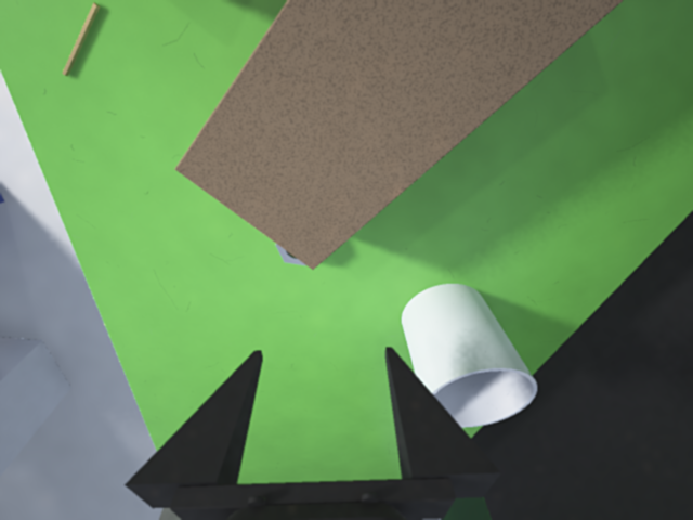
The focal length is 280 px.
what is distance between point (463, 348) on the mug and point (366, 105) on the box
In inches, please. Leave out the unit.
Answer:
7.6
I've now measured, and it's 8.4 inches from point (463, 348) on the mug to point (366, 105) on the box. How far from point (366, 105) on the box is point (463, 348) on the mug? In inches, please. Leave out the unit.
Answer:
8.4
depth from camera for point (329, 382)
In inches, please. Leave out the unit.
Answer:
16.8
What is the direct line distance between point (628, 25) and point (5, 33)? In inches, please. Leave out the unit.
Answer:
16.3
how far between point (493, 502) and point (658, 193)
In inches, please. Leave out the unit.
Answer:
34.8
